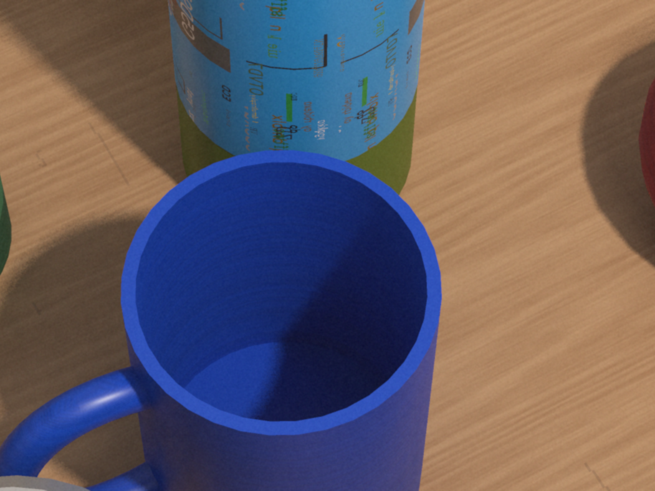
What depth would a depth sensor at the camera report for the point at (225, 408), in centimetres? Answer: 56.2 centimeters
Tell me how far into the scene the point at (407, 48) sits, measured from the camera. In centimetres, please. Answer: 53.3 centimeters
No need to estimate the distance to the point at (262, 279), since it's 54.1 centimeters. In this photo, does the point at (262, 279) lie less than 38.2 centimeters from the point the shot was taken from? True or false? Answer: False
